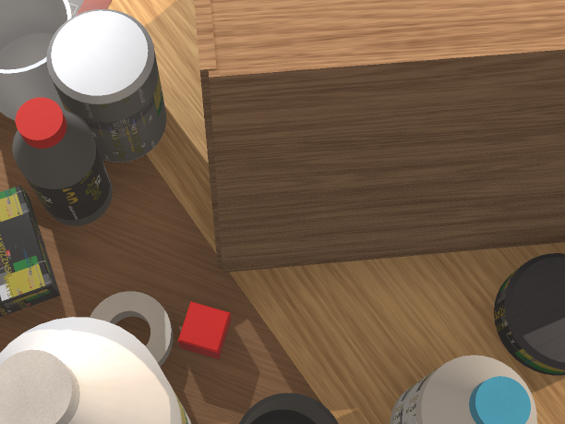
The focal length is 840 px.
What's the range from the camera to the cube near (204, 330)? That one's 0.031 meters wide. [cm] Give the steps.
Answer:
Real size ~ 3.1 cm (your figure)
Endpoints: (184, 324), (225, 336)
Size in the image = sqrt((225 - 184)**2 + (336 - 324)**2) = 43 px
Distance from the camera = focal length * real size / size in the image = 840 * 3.1 / 43 = 60.6 cm
